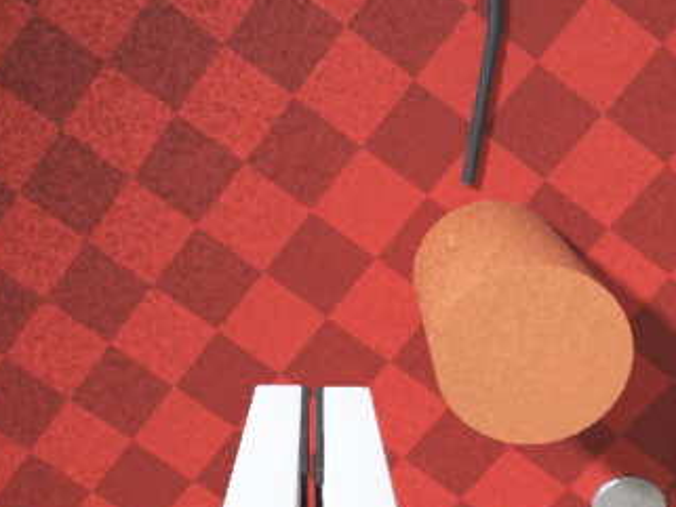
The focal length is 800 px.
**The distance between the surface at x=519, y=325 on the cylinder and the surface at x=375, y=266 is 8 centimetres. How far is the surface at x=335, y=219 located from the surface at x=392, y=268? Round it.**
3 centimetres

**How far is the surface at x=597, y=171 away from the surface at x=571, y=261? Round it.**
7 centimetres

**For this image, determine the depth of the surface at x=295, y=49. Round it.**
28 centimetres

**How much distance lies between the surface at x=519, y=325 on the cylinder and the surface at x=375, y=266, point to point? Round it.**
8 centimetres

